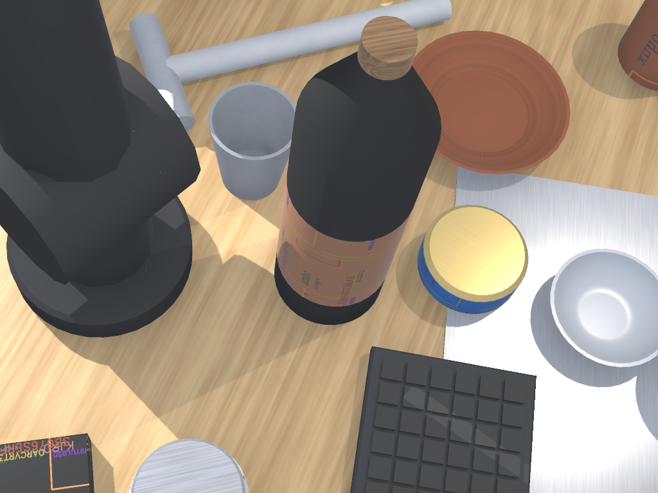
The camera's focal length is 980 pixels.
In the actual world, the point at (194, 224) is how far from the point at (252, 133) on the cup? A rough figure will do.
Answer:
Approximately 0.09 m.
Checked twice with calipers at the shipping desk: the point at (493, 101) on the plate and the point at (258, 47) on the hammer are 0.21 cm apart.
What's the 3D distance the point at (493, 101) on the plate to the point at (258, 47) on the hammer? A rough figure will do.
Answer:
About 0.21 m, going by the photo. Is 0.21 cm a typo?
